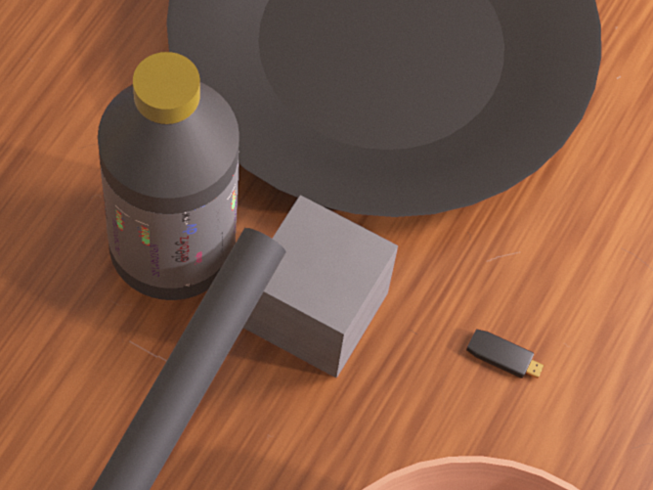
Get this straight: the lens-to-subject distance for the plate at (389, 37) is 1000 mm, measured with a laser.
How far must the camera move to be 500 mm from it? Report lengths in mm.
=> 500 mm.
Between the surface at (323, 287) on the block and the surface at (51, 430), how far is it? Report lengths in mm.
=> ~155 mm.
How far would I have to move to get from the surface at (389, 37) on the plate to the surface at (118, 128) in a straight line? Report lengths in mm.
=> ~232 mm.
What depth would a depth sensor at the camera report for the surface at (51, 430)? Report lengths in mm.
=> ~887 mm.
